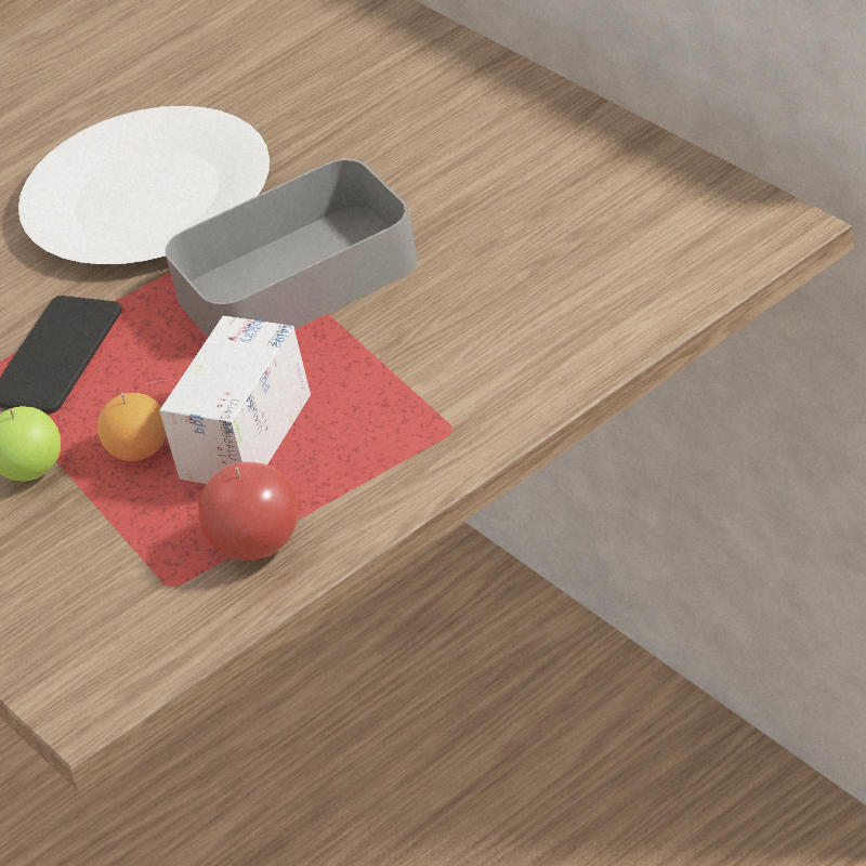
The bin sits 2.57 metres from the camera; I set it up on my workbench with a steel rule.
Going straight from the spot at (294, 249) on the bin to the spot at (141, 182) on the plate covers 0.21 metres.
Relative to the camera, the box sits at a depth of 2.31 metres.
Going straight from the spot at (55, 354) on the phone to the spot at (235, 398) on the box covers 0.27 metres.
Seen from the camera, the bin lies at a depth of 2.57 metres.
